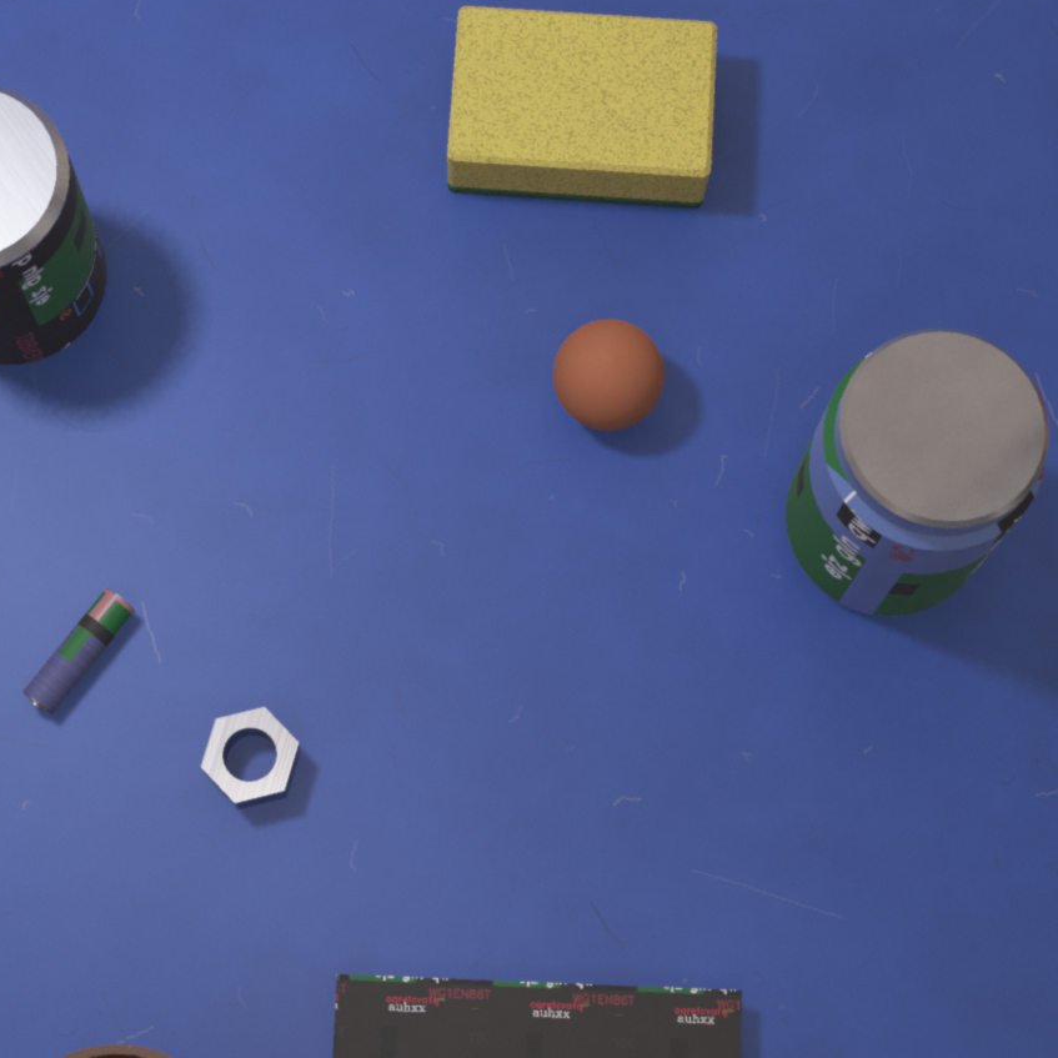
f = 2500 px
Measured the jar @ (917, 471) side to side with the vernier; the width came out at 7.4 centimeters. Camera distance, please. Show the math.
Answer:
Actual size = 7.4 cm (given)
Endpoints: (824, 411), (1006, 532)
Apparent size = √((1006 − 824)² + (532 − 411)²) = 219 px
Distance from the camera = focal length × actual size / apparent size = 2500 × 7.4 / 219 = 84.5 cm
